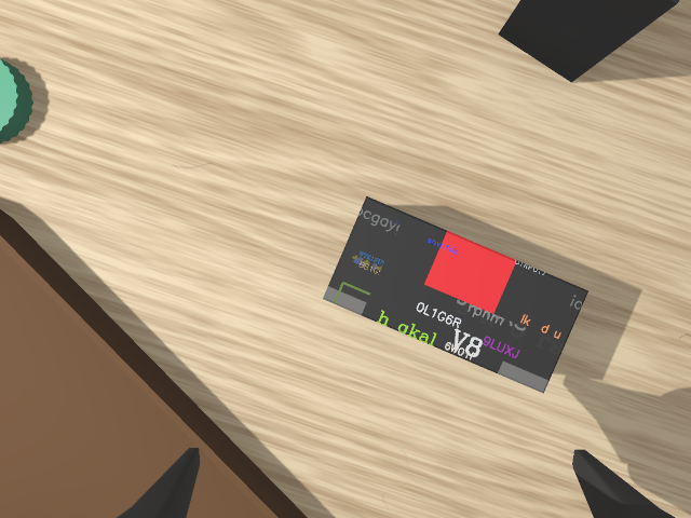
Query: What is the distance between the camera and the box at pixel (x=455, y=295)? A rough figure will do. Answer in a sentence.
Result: The distance between the lens and the box at pixel (x=455, y=295) is 10 in.
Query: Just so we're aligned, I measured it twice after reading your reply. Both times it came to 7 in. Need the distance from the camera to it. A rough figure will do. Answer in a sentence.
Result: The camera sees the box at pixel (x=455, y=295) at a depth of 7 in.
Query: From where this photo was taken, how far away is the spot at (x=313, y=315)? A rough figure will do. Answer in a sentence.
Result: The distance between the lens and the spot at (x=313, y=315) is 8 in.
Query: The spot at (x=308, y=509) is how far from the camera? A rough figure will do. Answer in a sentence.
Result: The range from the camera to the spot at (x=308, y=509) is 9 in.
